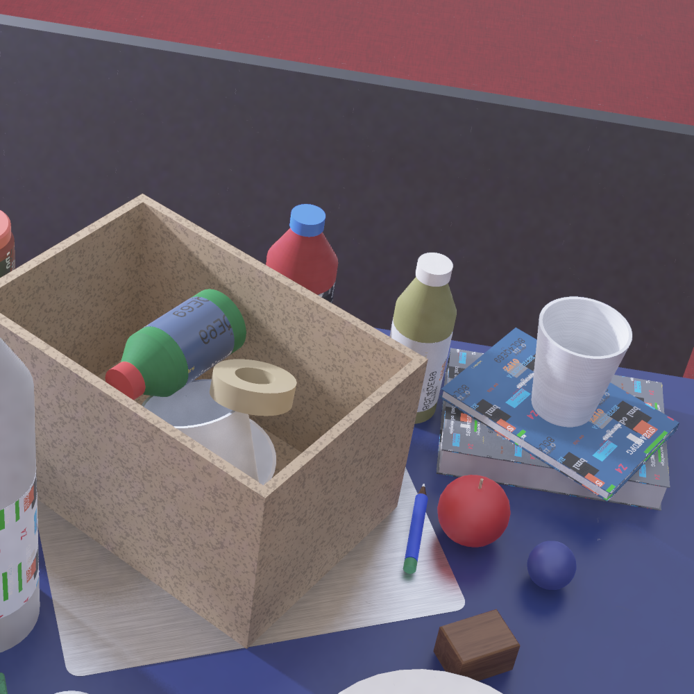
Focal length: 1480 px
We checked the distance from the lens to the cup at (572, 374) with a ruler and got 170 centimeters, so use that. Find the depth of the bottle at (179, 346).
Measured from the camera, the bottle at (179, 346) is 156.6 centimeters away.
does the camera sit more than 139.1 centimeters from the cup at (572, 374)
yes
